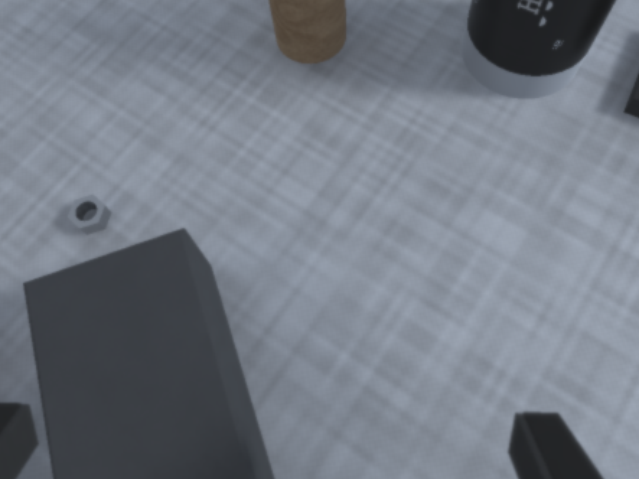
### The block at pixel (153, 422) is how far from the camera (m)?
0.159

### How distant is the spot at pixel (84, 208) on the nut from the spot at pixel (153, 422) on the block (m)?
0.103

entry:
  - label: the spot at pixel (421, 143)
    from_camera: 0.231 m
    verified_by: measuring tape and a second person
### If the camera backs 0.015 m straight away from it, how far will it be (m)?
0.246

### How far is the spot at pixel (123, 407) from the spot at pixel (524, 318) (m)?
0.135

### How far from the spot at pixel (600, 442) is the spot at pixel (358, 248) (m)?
0.104

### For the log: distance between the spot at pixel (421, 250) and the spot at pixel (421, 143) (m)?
0.047

